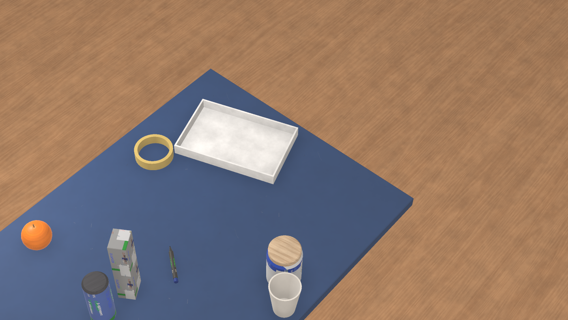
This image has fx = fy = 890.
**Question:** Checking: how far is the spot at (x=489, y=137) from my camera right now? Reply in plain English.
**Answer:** Around 3.17 metres.

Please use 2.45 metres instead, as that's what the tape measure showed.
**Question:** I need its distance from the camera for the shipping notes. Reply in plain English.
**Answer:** It's 2.45 metres away.

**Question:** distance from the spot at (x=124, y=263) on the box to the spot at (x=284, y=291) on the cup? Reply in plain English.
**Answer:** It comes to 0.26 metres.

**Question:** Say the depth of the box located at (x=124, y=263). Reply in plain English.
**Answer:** 1.37 metres from the camera.

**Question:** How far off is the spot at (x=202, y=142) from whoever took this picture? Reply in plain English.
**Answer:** The depth is 1.66 metres.

